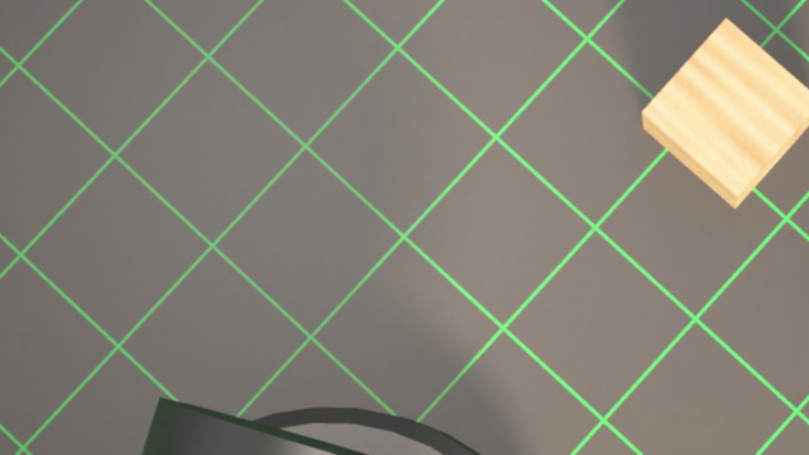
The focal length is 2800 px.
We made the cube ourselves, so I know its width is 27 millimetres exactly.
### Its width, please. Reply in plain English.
No need to estimate: it's 27 millimetres.

